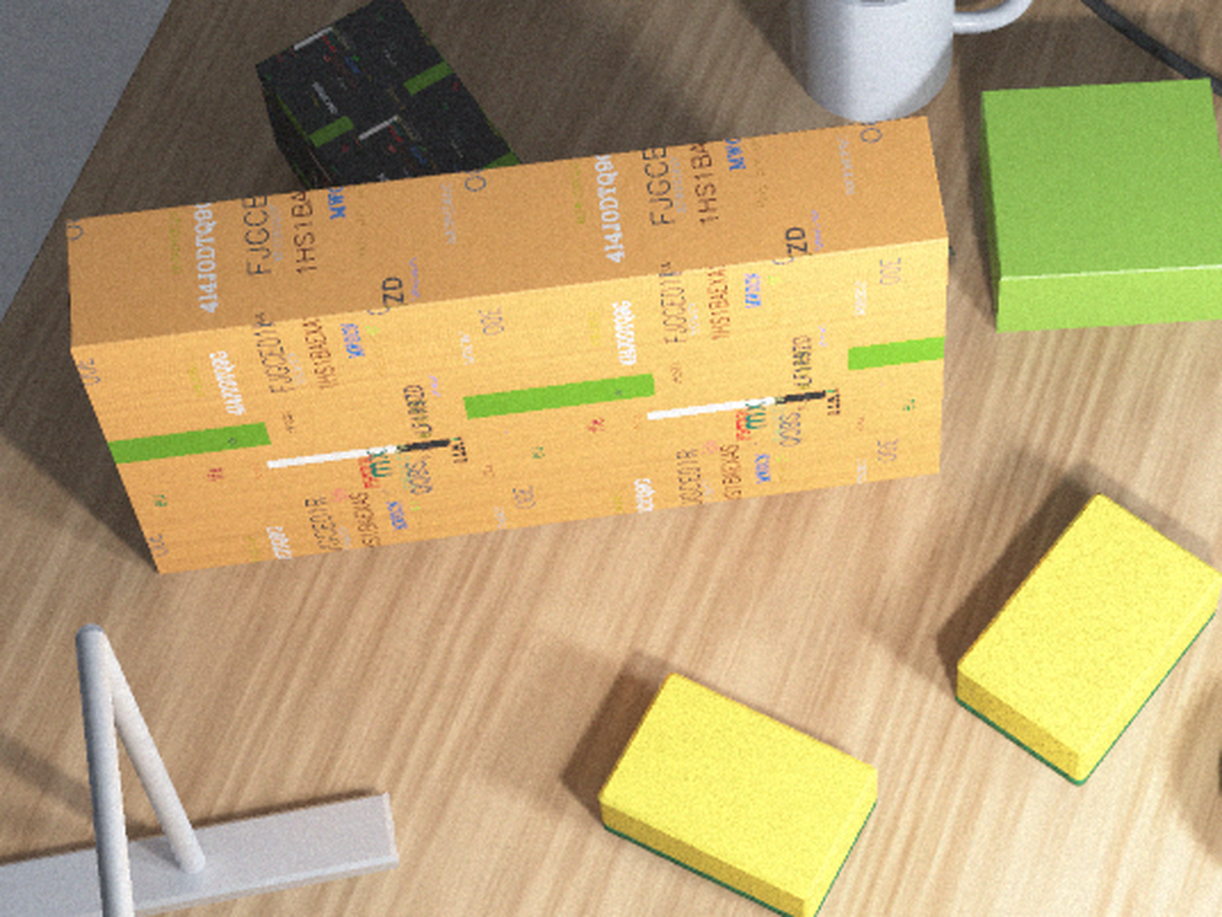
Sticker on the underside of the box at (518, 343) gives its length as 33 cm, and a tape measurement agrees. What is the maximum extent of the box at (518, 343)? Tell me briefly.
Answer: Based on your figure, 33 cm.
